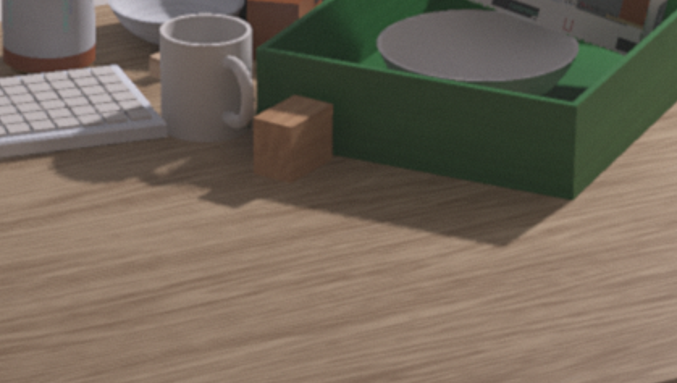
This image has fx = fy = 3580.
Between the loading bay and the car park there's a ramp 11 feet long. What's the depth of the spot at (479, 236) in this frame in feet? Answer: 8.4 feet, roughly.
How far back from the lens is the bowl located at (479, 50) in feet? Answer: Roughly 9.4 feet.
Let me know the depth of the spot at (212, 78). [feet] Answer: Roughly 8.9 feet.
